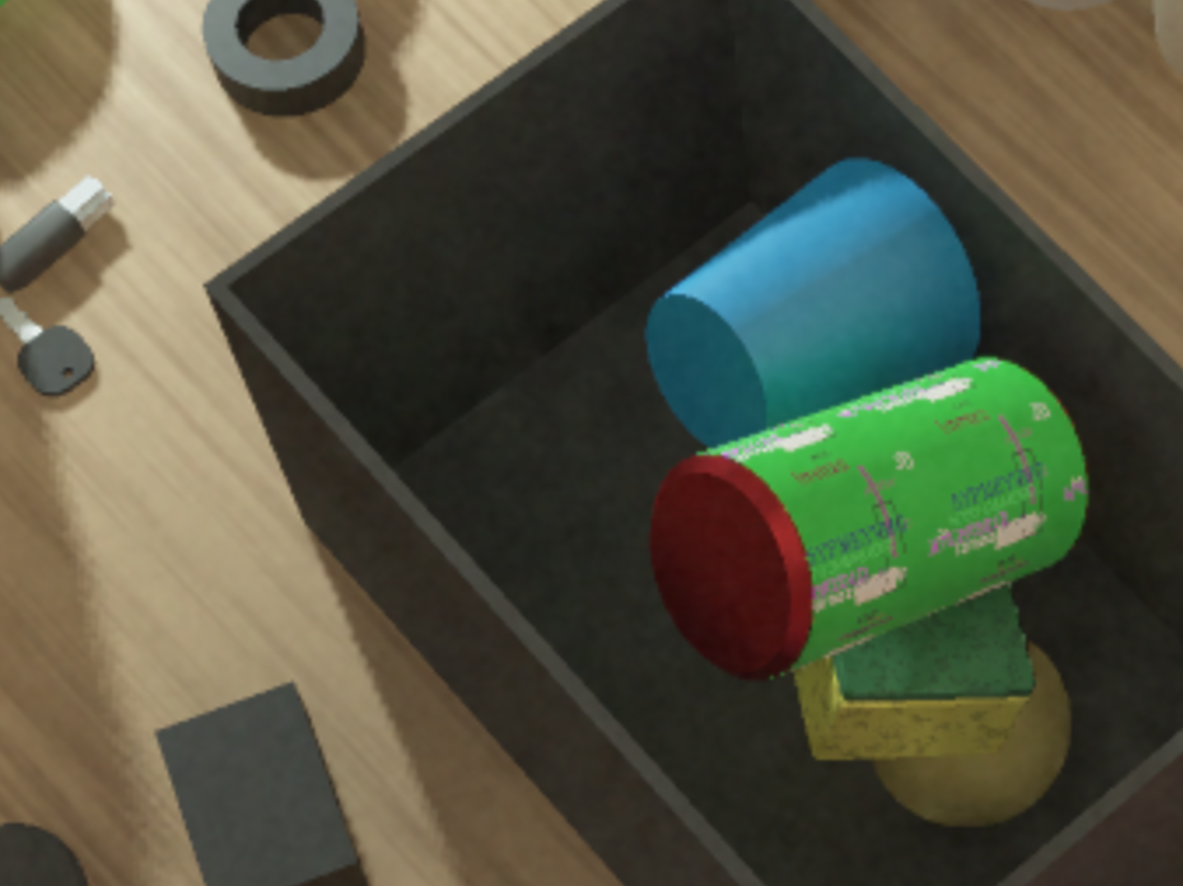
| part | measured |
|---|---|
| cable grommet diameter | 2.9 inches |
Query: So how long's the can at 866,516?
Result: Around 5.2 inches.
